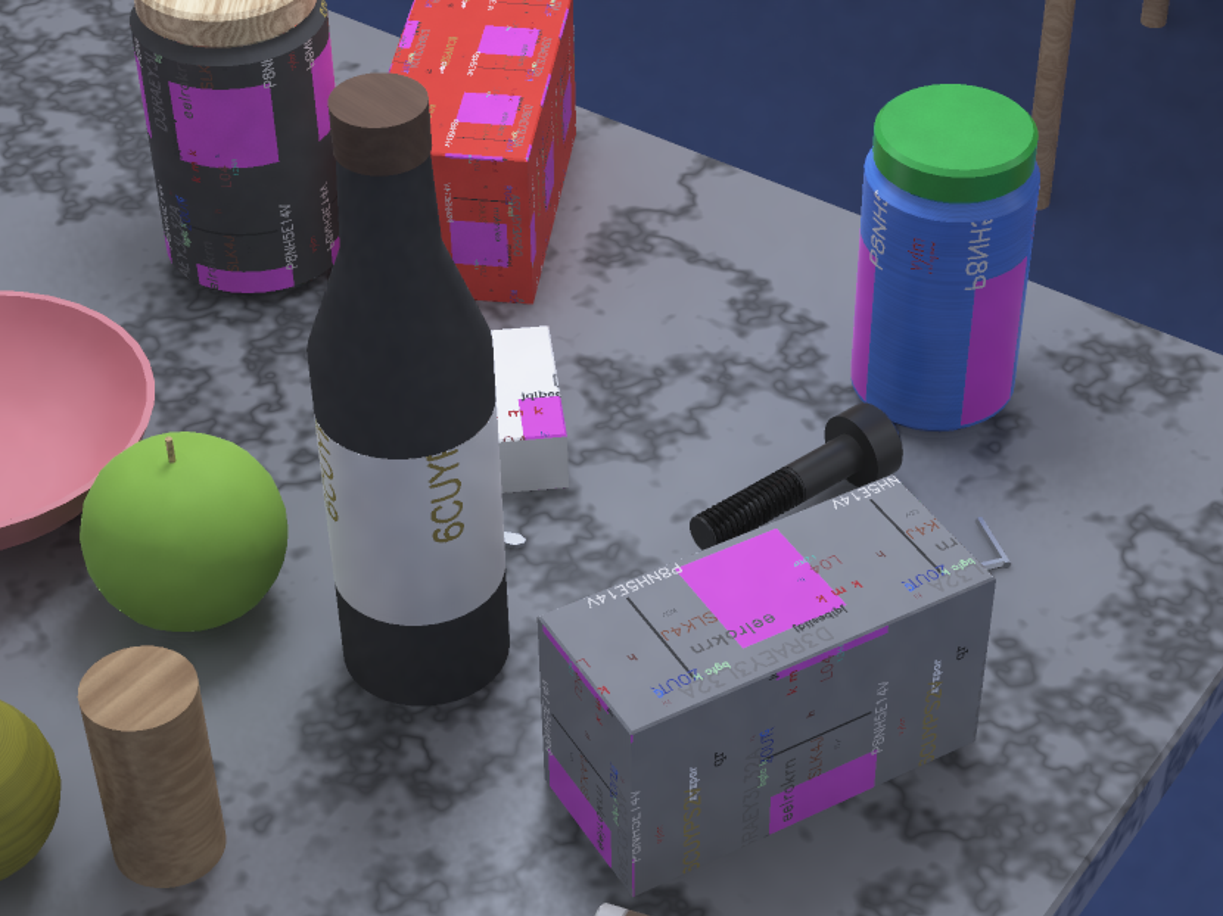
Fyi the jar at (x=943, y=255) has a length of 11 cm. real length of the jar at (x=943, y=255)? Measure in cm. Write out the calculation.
Physical span = 11.0 cm (from the question)
So the length is 11.0 cm.
